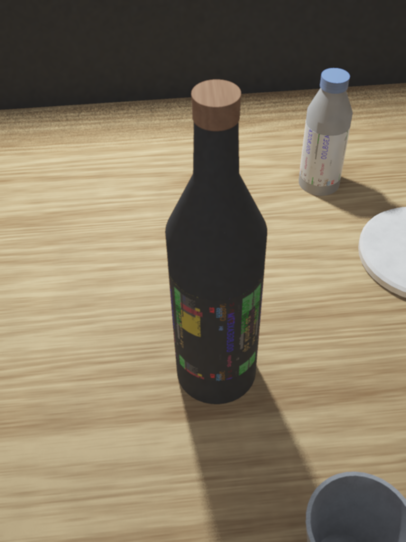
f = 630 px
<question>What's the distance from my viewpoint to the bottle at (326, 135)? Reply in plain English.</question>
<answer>Its depth is about 0.706 m.</answer>
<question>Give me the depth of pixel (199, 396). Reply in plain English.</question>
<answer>Estimated at 0.577 m.</answer>
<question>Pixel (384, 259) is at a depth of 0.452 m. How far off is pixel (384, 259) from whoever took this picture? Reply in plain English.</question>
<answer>It's 0.452 m away.</answer>
